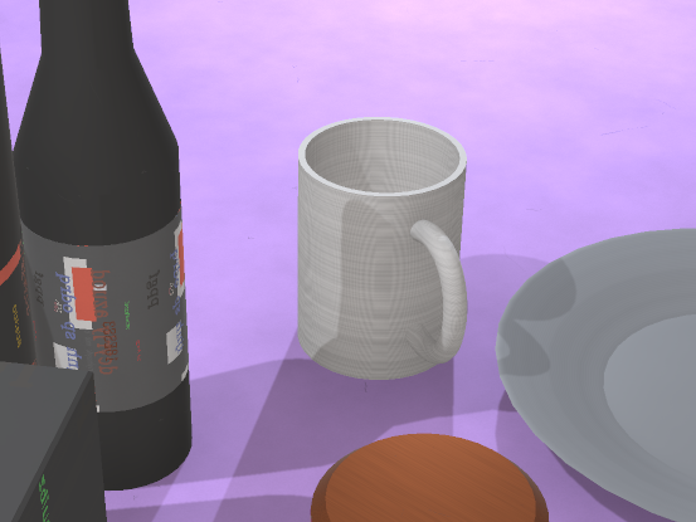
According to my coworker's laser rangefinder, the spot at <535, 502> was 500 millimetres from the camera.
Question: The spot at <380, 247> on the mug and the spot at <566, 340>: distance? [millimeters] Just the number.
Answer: 133

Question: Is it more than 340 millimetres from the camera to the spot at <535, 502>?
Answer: Yes

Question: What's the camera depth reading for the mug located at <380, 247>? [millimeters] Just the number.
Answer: 765

